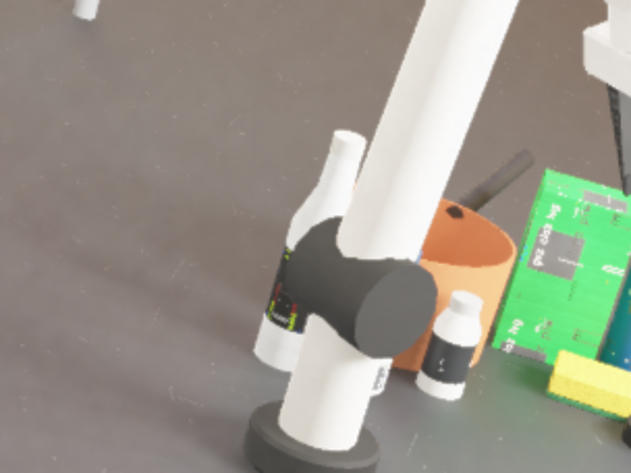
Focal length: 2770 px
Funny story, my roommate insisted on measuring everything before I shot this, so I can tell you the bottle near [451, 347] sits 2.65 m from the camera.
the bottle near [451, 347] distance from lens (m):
2.65
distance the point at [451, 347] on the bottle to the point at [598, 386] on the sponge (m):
0.17
